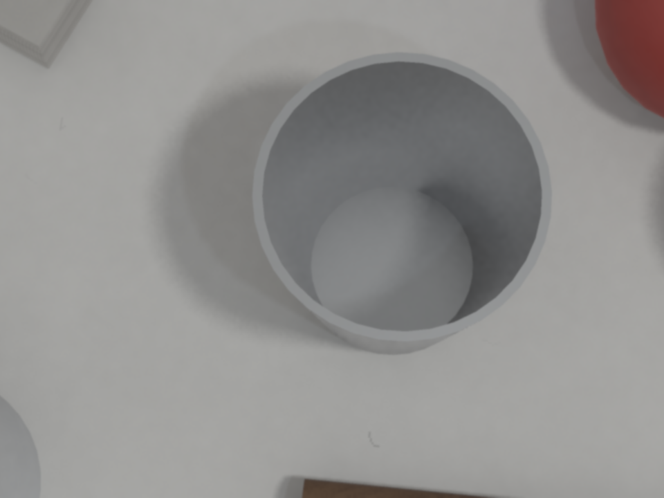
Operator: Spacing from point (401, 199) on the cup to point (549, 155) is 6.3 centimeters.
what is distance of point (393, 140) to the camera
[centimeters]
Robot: 65.7 centimeters
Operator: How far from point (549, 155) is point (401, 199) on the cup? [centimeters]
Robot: 6.3 centimeters
